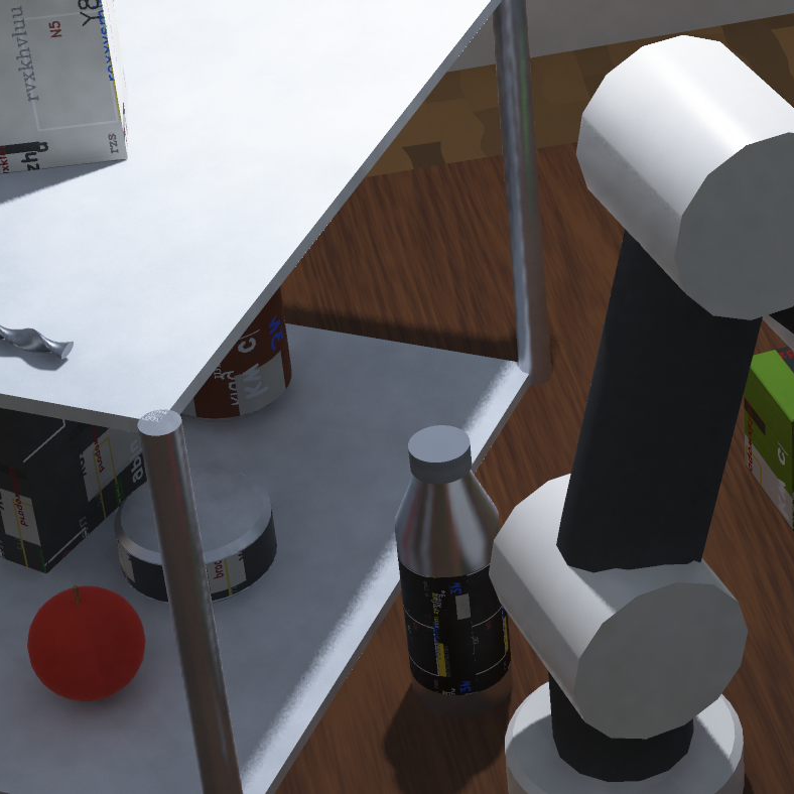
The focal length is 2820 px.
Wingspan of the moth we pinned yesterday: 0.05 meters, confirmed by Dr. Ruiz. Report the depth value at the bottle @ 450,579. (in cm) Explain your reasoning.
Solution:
Real span ≈ 4.4 cm
Endpoints: (400, 576), (488, 567)
Apparent span = √((488 - 400)² + (576 - 567)²) = 88 px
Depth = focal length · real span / apparent span = 2820 · 4.4 / 88 = 141.0 cm
